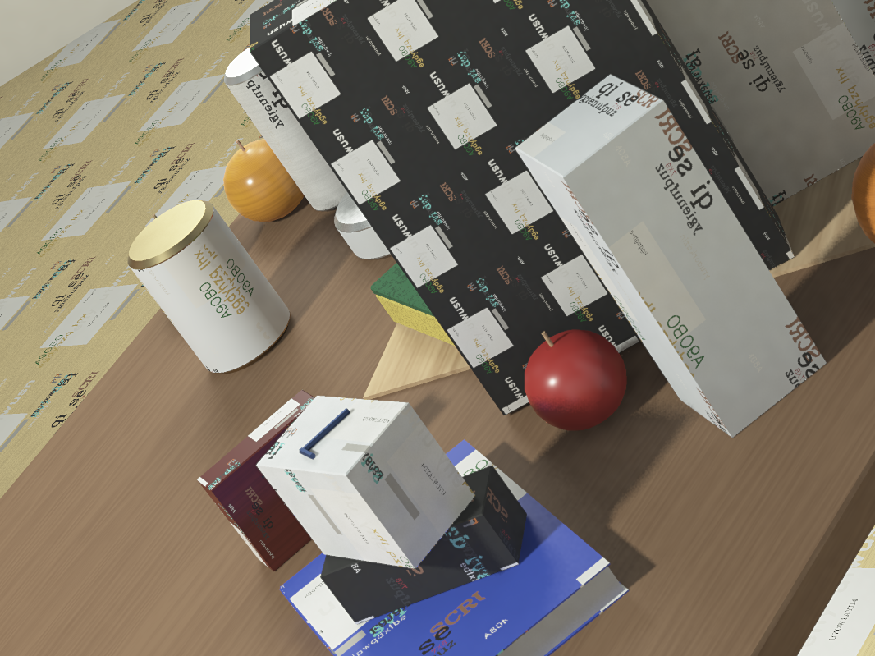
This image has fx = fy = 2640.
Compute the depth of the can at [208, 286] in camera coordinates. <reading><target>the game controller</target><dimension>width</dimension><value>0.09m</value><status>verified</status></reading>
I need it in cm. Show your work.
Physical size ~ 7.3 cm
Opposite edges: (169, 318), (250, 256)
Apparent size = sqrt((250 - 169)**2 + (318 - 256)**2) = 102 px
Depth = focal length * physical size / apparent size = 2640 * 7.3 / 102 = 188.9 cm
